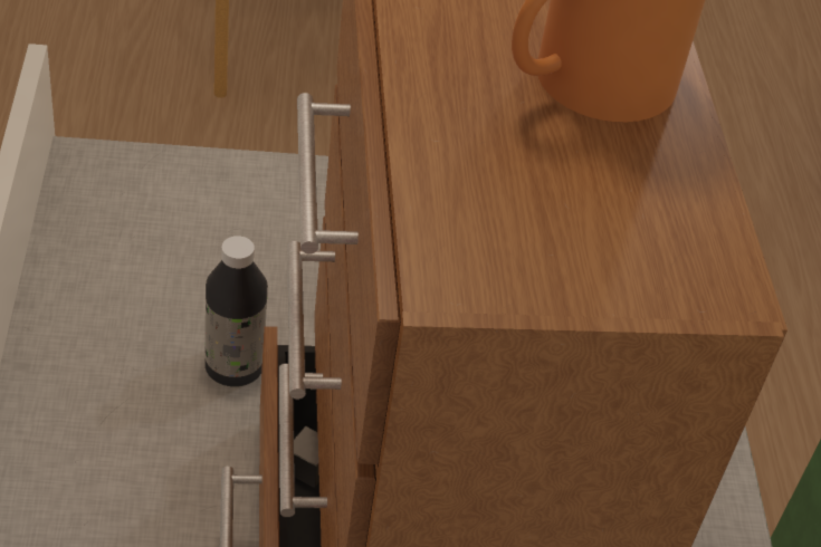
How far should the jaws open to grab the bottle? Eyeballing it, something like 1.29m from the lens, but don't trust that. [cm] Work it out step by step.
Depth: about 139.3 cm
Edges: (205, 310), (265, 312)
Apparent span = sqrt((265 - 205)^2 + (312 - 310)^2) = 60 px
Focal length: about 1460 px
Real span = depth * apparent span / focal length = 139.3 * 60 / 1460 = 5.7 cm
